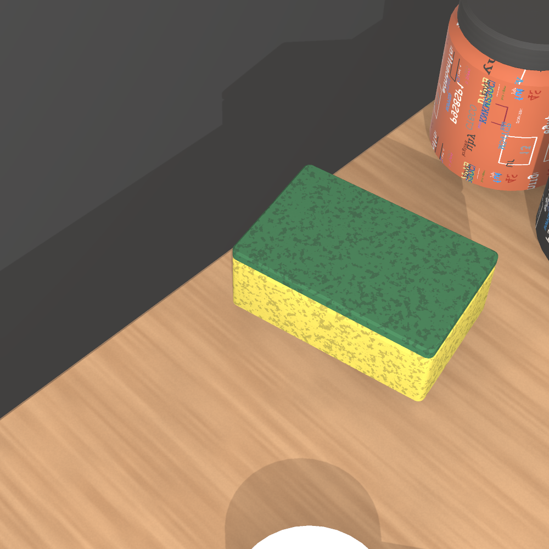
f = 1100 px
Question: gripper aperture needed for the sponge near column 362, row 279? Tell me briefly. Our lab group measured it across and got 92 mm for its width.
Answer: 92 mm

